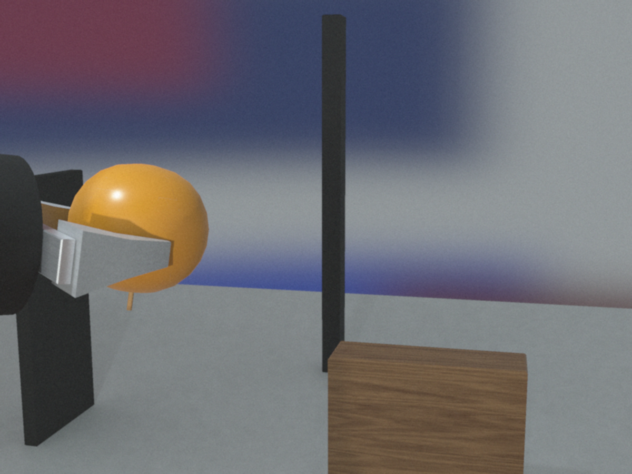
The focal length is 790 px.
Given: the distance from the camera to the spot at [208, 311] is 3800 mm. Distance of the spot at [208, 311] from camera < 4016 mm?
Yes
